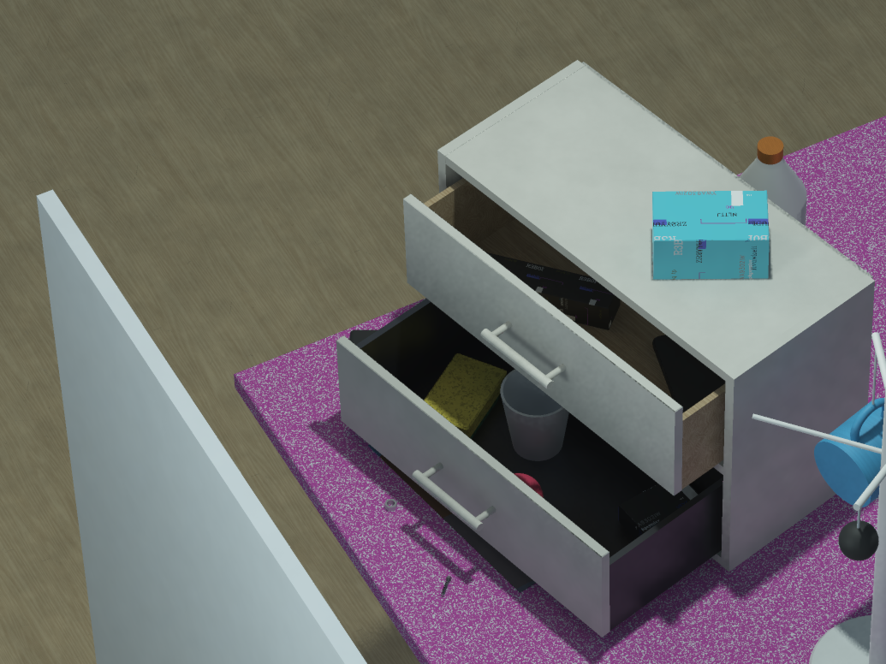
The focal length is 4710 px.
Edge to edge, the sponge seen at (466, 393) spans 0.07 metres.
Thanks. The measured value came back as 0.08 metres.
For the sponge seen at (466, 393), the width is 0.08 metres.
